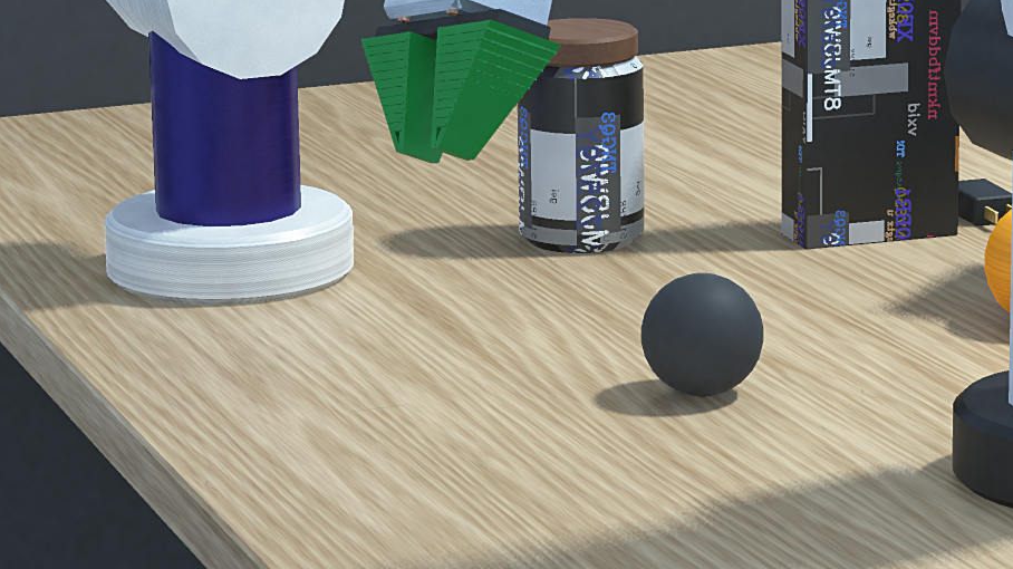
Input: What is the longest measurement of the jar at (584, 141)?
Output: 0.13 meters
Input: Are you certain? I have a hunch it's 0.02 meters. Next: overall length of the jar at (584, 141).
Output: 0.13 meters
